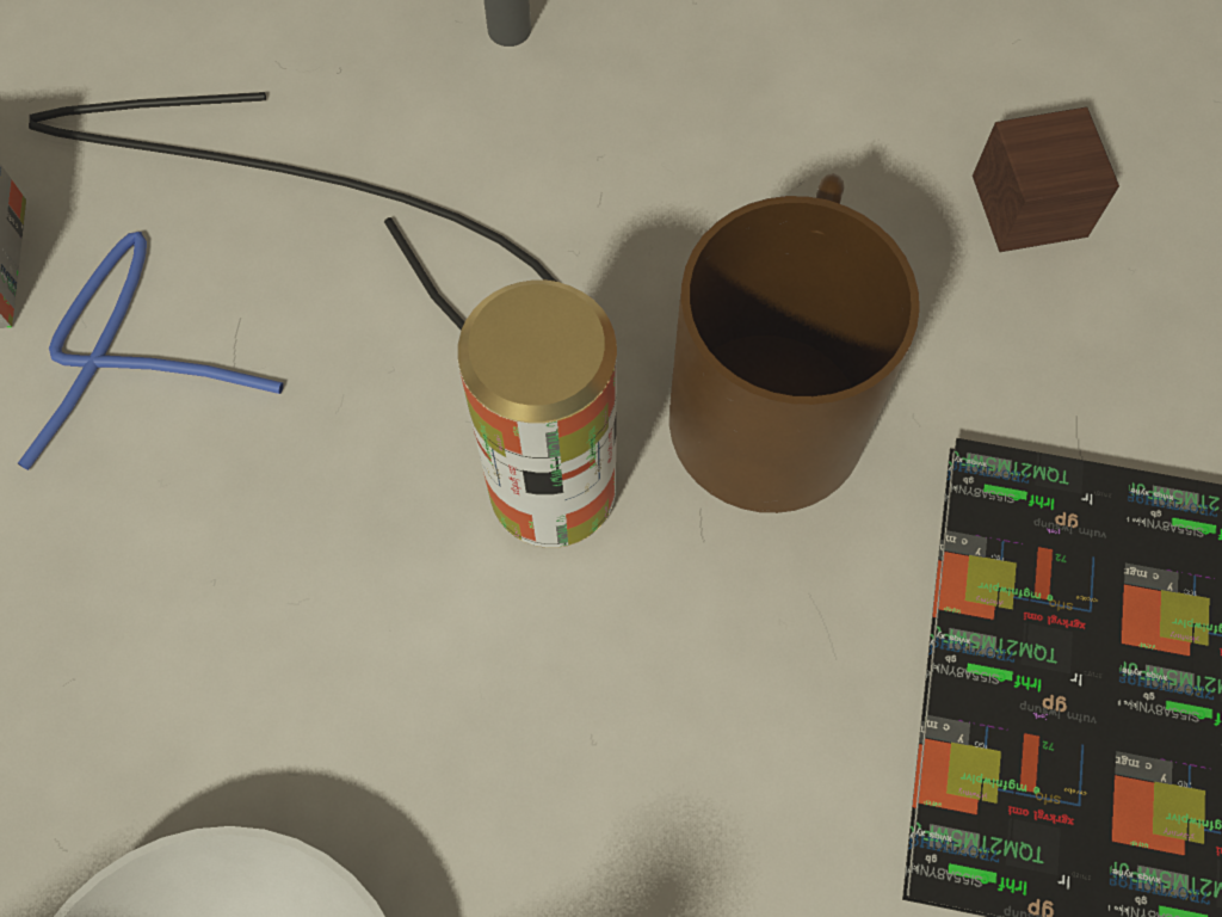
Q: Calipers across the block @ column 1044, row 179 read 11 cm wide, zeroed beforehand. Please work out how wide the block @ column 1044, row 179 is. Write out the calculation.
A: Actual size ≈ 11.0 cm (given)
No estimate is needed, so the answer is 11.0 cm.
